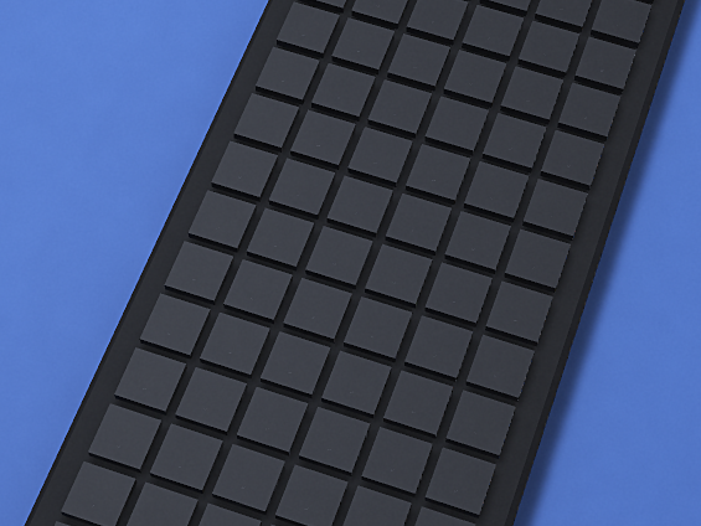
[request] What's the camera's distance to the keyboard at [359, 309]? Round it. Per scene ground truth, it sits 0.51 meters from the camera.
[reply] 0.51 meters.
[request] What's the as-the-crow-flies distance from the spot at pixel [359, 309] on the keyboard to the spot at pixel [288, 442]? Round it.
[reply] 0.05 meters.
